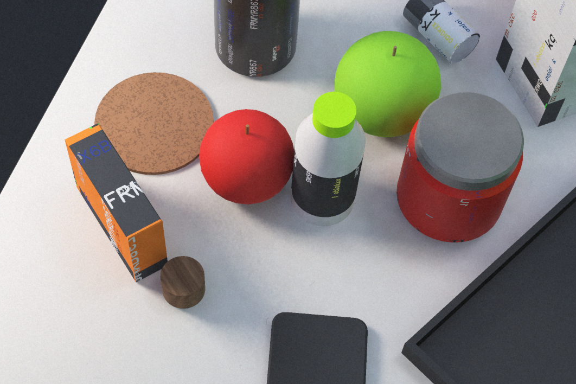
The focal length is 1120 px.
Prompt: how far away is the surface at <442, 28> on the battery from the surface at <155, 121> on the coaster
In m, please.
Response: about 0.251 m

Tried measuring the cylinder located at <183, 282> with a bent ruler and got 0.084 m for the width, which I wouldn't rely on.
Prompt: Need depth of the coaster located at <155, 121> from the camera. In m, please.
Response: about 0.916 m

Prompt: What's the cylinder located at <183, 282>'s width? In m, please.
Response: about 0.032 m

